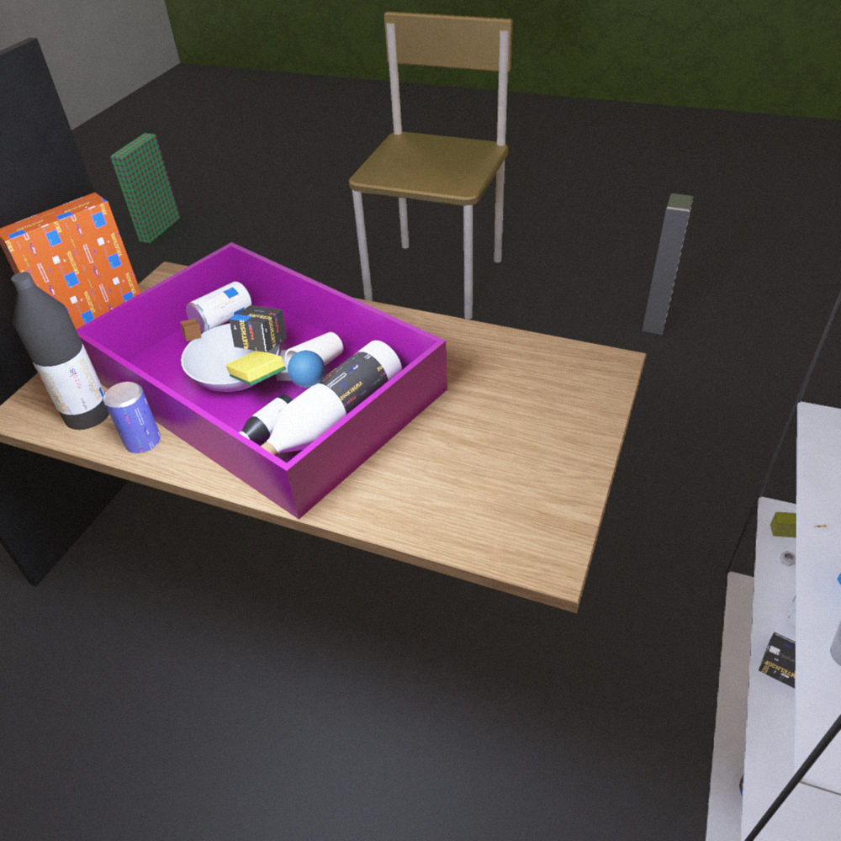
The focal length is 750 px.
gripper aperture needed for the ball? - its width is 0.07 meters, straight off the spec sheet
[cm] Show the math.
Real size = 7.0 cm (from the question)
No estimate is needed, so the answer is 7.0 cm.
